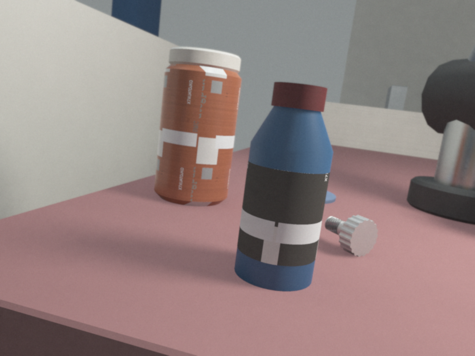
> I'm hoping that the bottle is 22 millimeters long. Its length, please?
Along its longest axis, the bottle measures 114 millimeters.
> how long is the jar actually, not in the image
The span of the jar along its longest direction is 142 millimeters.
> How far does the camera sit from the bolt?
The distance from the camera to the bolt is 287 millimeters.
